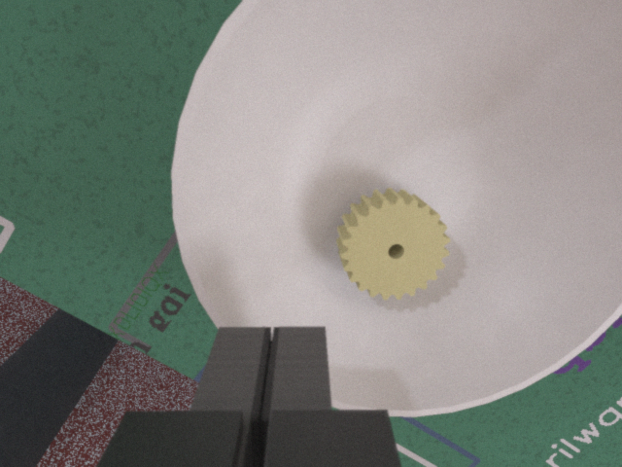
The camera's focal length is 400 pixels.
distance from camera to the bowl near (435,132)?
Estimated at 159 millimetres.
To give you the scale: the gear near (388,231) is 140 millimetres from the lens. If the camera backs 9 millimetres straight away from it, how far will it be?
That comes to 149 millimetres.
